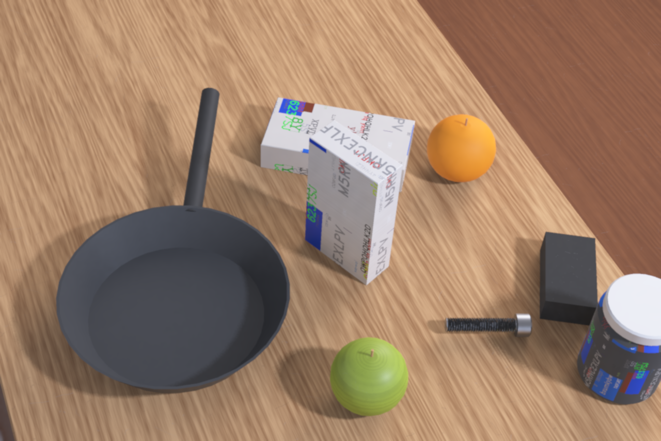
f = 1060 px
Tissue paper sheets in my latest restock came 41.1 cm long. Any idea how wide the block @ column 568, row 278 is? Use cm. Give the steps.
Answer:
Depth: about 115.3 cm
Edges: (539, 278), (596, 278)
Size in pixels = 596 - 539 = 57 px
True size = depth * size in pixels / focal length = 115.3 * 57 / 1060 = 6.2 cm
